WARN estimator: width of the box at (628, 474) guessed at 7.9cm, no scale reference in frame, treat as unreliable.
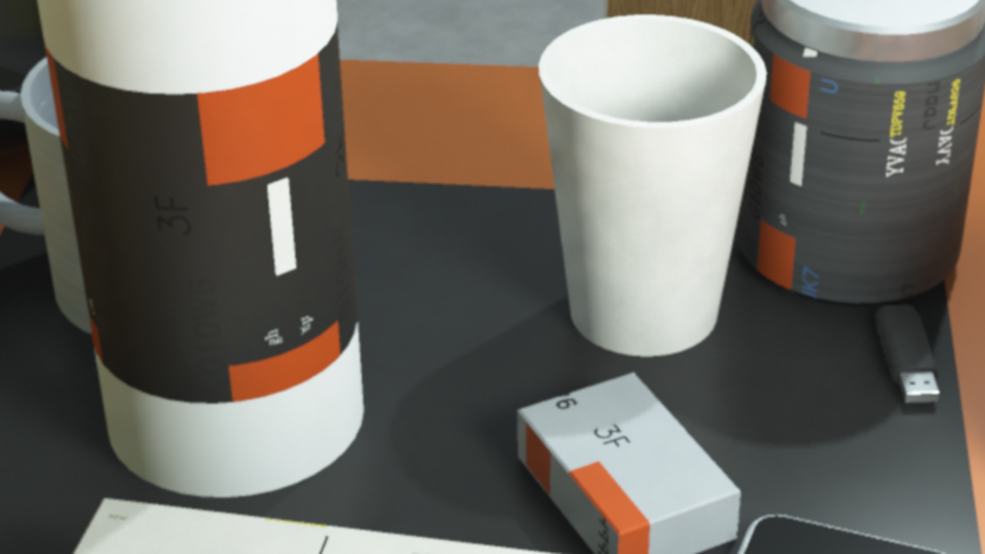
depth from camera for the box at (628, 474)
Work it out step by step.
True span ≈ 5.0 cm
Endpoints: (569, 519), (684, 429)
Span in pixels = √((684 − 569)² + (519 − 429)²) = 146 px
Focal length ≈ 2050 px
Distance = focal length × true span ÷ span in pixels = 2050 × 5.0 ÷ 146 = 70.2 cm
